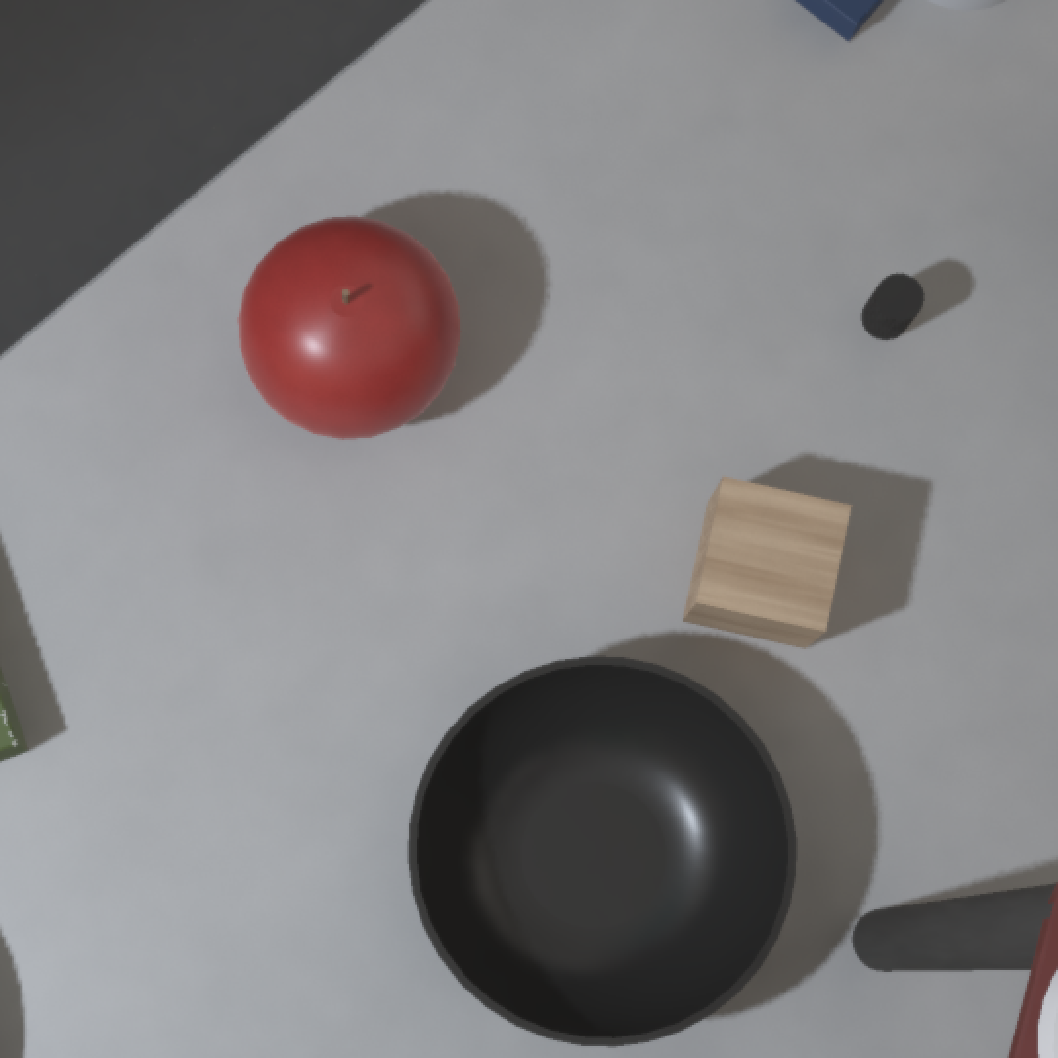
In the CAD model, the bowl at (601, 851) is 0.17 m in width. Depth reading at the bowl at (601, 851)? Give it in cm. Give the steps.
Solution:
True size = 17.0 cm (from the question)
Opposite edges: (409, 850), (794, 850)
Size in pixels = 794 - 409 = 385 px
Focal length ≈ 2490 px
Depth = focal length × true size / size in pixels = 2490 × 17.0 / 385 = 109.9 cm
